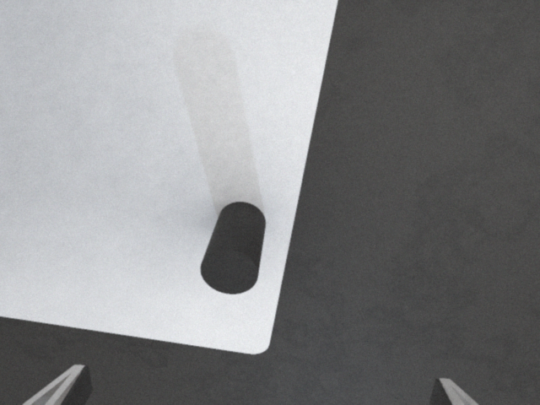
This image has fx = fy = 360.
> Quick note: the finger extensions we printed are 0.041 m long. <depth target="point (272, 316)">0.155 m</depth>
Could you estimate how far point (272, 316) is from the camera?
0.155 m
